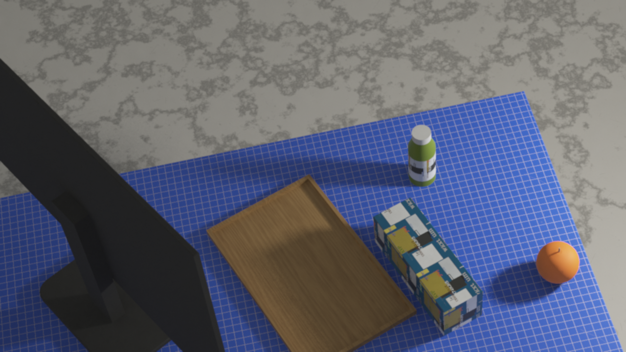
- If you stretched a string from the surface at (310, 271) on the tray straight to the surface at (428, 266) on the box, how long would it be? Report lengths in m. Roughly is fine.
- I'd say 0.2 meters.
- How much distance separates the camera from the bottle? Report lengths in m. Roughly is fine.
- Estimated at 2.1 meters.
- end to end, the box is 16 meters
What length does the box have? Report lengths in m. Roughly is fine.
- 16 meters can't be right. It looks like about 0.2 meters.
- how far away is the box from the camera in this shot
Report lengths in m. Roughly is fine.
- I'd estimate 2 meters.
